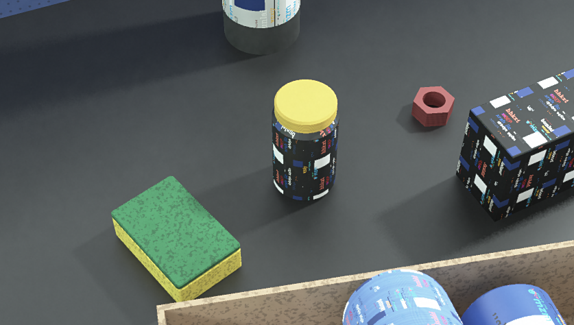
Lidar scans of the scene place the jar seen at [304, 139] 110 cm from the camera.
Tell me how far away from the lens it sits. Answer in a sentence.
Relative to the camera, the jar seen at [304, 139] sits at a depth of 110 cm.
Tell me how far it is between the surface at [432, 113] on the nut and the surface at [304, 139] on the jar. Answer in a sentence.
The 3D distance between the surface at [432, 113] on the nut and the surface at [304, 139] on the jar comes to 24.8 cm.
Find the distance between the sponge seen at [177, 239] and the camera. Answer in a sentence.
Relative to the camera, the sponge seen at [177, 239] sits at a depth of 110.2 cm.
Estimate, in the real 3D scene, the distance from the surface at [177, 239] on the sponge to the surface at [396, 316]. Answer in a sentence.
A string stretched from the surface at [177, 239] on the sponge to the surface at [396, 316] would measure 35.1 cm.
